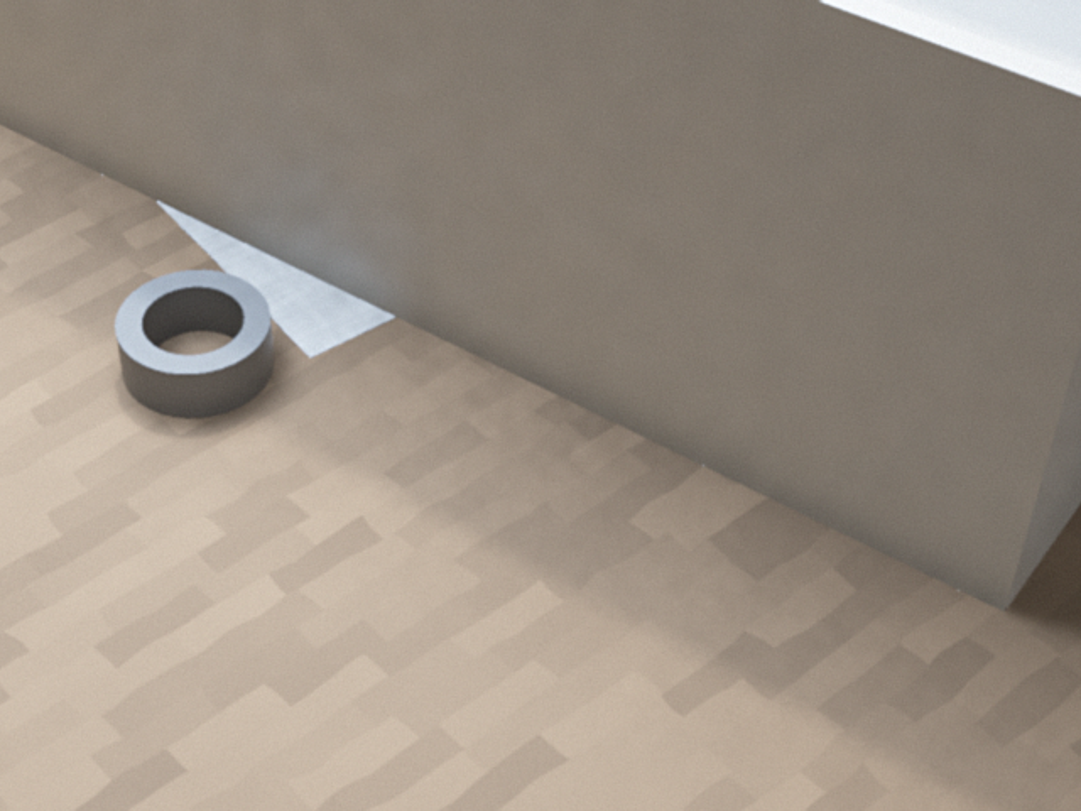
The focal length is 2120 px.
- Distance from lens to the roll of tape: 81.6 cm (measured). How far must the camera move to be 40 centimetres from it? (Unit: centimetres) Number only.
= 41.6
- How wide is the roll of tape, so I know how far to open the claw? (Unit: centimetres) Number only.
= 5.9
